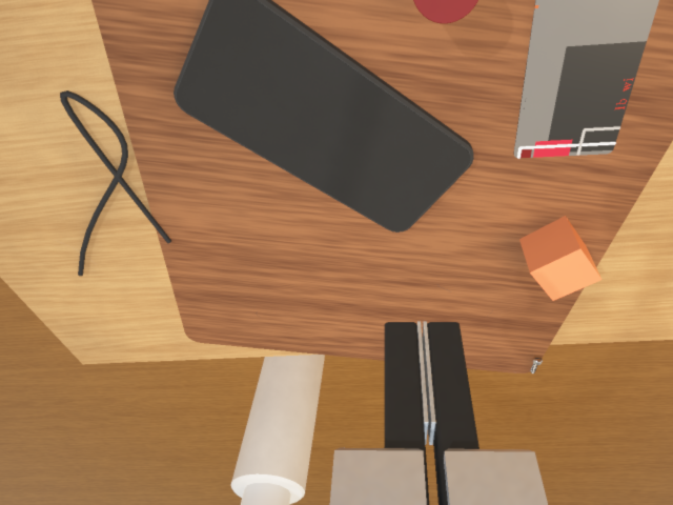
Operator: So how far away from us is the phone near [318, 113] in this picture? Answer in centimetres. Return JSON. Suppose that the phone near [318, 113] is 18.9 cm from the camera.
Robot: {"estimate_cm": 18.9}
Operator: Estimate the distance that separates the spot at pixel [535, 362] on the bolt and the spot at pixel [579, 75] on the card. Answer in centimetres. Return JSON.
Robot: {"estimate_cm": 18.8}
